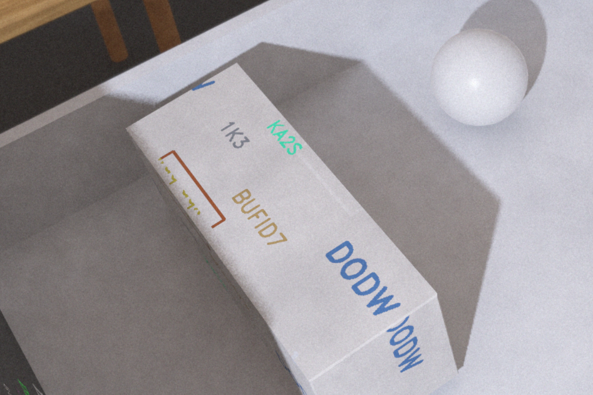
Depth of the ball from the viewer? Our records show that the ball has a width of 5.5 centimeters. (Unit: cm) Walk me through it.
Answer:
True size = 5.5 cm, as given
Opposite edges: (444, 42), (513, 111)
Size in the image = sqrt((513 - 444)^2 + (111 - 42)^2) = 98 px
Focal length: about 1240 px
Distance = focal length * true size / size in the image = 1240 * 5.5 / 98 = 69.6 cm
